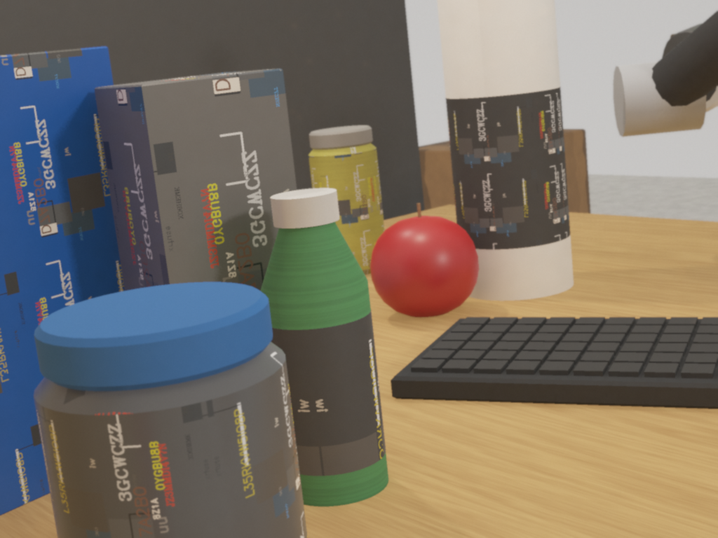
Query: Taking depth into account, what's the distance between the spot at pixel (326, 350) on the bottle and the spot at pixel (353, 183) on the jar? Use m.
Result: 0.495 meters
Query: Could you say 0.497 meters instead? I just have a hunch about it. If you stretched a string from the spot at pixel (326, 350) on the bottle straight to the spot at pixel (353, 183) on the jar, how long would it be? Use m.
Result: 0.495 meters
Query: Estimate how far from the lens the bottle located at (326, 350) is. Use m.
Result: 0.49 meters
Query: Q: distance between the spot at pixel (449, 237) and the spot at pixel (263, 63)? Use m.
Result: 0.508 meters
